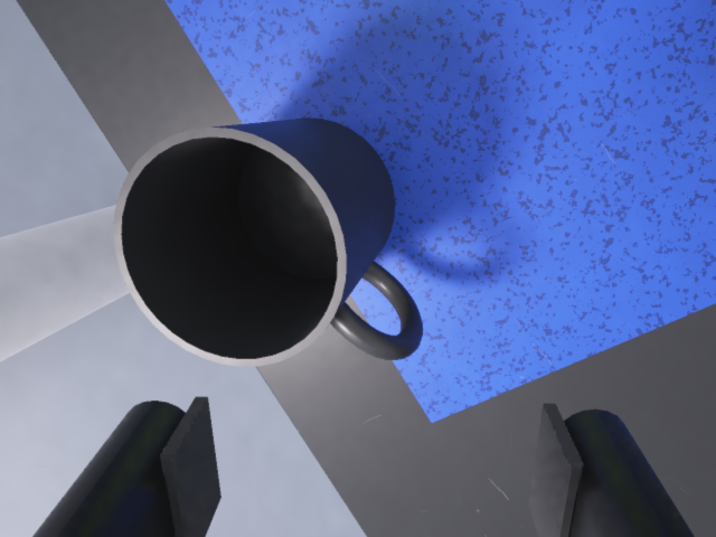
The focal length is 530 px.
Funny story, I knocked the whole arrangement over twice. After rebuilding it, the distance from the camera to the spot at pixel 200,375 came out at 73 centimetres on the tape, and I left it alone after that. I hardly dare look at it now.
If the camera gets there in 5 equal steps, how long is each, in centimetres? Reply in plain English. It works out to 14.6 centimetres.
